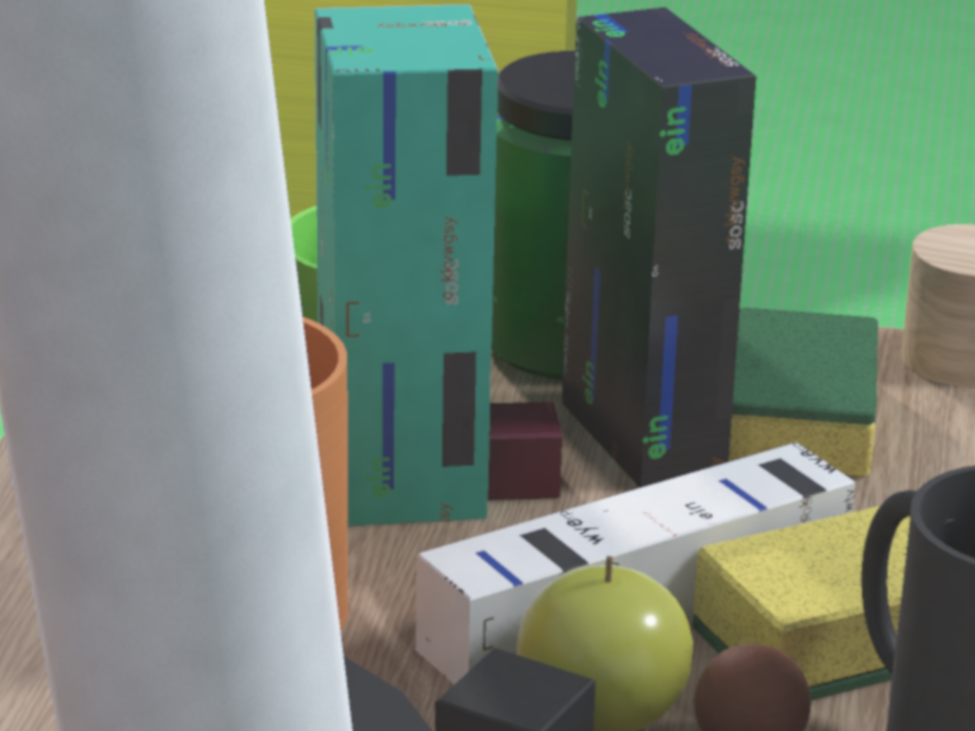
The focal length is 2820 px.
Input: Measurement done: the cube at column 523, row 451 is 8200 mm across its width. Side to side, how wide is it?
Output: That 8200 mm doesn't fit this picture. I'd estimate 31 mm.
